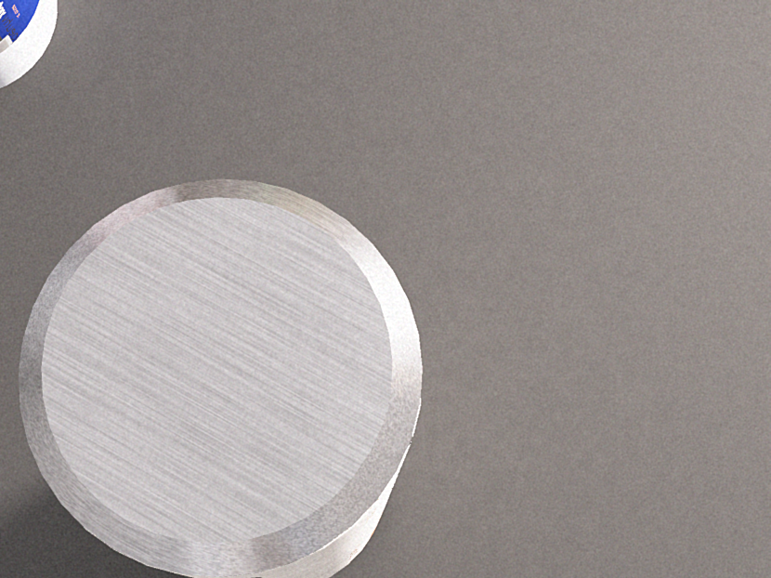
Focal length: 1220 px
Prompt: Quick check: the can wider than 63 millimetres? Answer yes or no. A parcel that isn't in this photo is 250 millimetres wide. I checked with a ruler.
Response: no

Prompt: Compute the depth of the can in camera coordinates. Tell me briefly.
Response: The distance between the lens and the can is 156 millimetres.

